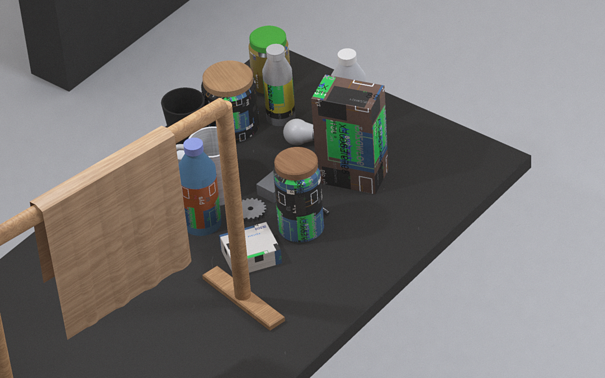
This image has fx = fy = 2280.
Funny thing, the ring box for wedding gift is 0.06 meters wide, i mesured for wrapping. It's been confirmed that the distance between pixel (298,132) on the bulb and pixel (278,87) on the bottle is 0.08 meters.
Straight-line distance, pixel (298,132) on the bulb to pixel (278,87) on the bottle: 0.08 meters.
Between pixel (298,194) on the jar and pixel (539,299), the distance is 1.07 meters.
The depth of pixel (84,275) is 3.06 meters.
